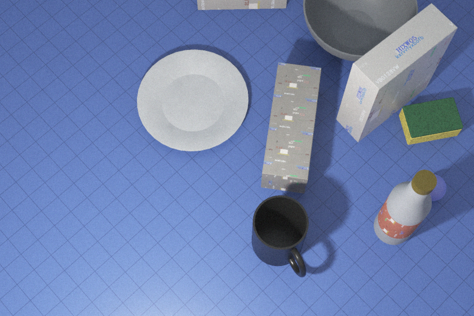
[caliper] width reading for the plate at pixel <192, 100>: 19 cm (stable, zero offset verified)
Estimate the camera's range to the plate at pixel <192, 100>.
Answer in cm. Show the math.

Physical size ≈ 19.0 cm (given)
Endpoints: (137, 100), (248, 100)
Size in pixels = 248 − 137 = 111 px
Focal length ≈ 760 px
Depth = focal length × physical size / size in pixels = 760 × 19.0 / 111 = 130.1 cm
